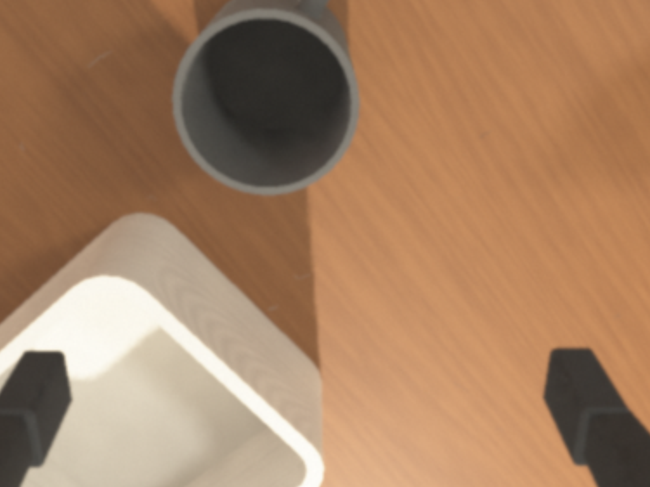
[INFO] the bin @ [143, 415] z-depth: 18 inches
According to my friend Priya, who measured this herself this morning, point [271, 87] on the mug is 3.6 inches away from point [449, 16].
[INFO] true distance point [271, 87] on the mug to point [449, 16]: 3.6 inches
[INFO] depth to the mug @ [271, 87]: 15.3 inches
